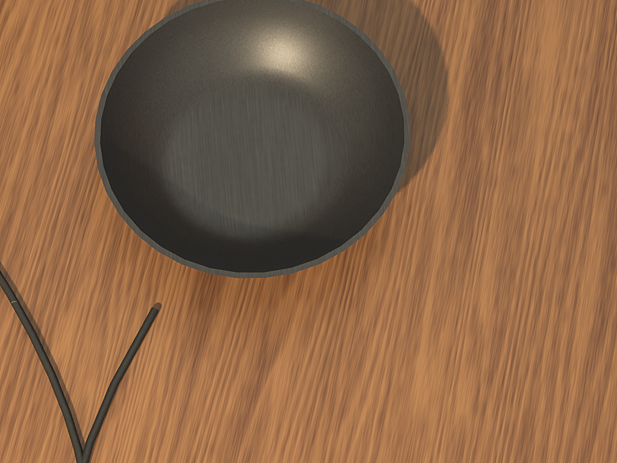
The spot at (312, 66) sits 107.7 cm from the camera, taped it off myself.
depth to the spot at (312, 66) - 107.7 cm
